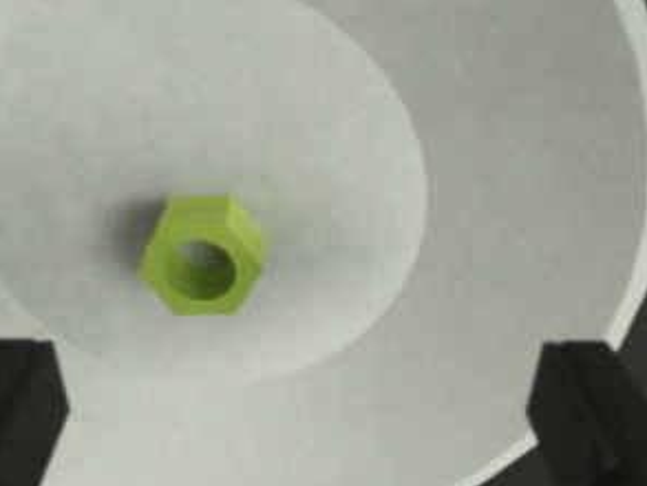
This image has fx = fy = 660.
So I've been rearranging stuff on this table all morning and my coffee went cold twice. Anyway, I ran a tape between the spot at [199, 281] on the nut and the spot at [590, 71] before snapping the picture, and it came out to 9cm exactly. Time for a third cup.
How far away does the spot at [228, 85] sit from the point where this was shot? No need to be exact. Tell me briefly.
Depth: 13cm.
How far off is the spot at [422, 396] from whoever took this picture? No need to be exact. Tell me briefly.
Depth: 16cm.
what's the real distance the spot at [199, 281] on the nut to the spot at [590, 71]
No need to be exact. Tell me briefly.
It's 9cm, as stated.
